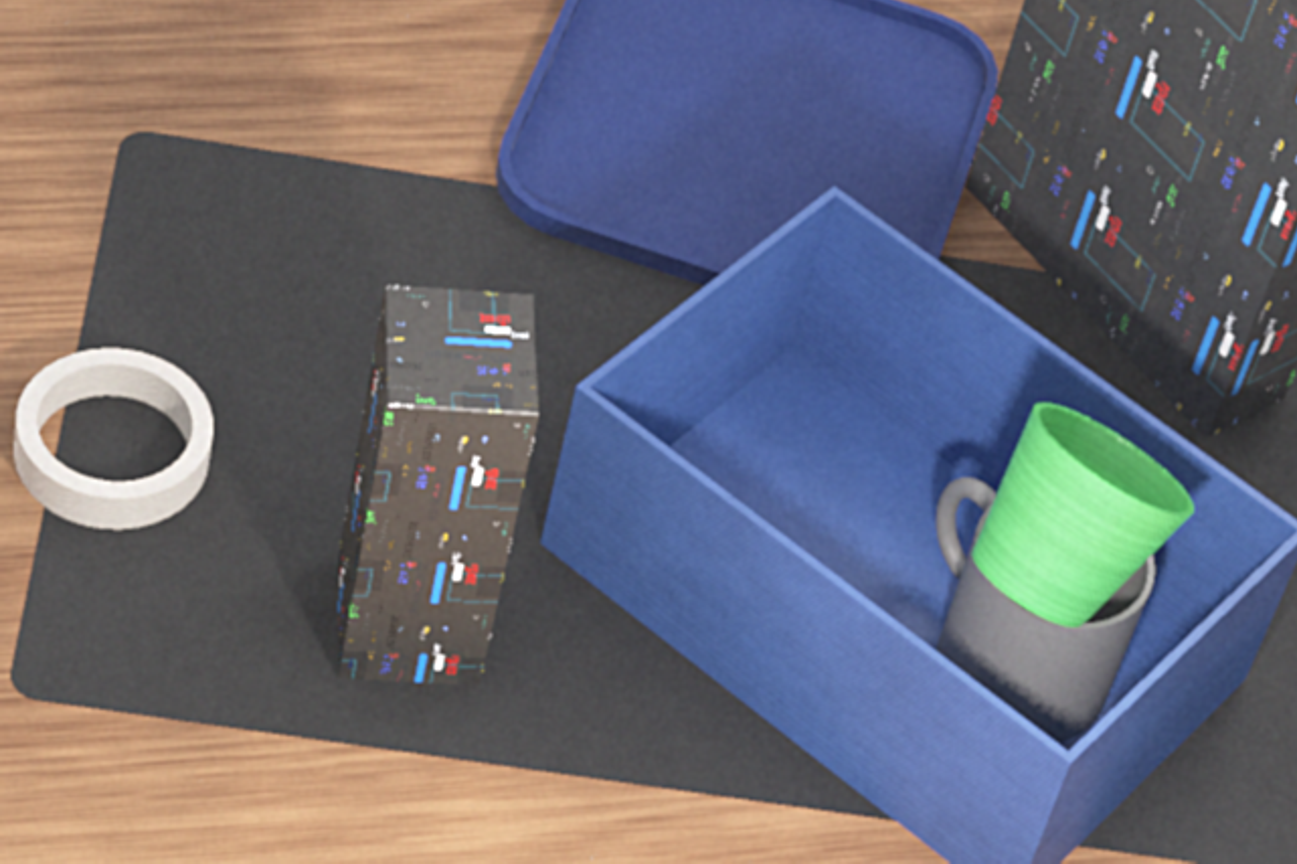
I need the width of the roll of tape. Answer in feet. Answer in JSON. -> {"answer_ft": 0.3}
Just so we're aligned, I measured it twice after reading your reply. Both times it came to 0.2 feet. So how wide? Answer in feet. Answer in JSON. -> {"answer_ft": 0.2}
